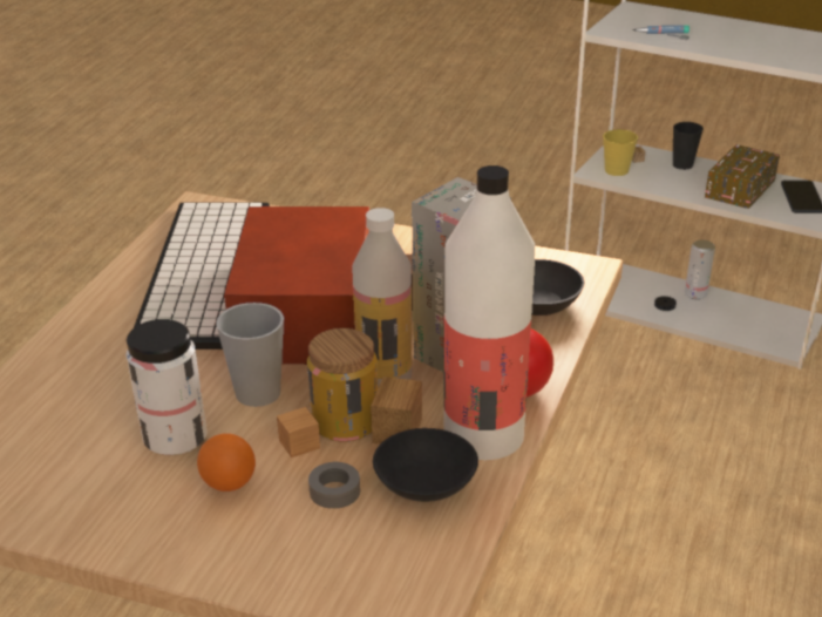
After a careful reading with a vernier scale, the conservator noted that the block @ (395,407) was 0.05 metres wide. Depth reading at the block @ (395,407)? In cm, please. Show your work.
Physical size ≈ 5.0 cm (from the question)
Edges: (372, 410), (421, 410)
Size in pixels = 421 - 372 = 49 px
Focal length ≈ 1220 px
Depth = focal length · physical size / size in pixels = 1220 · 5.0 / 49 = 124.5 cm
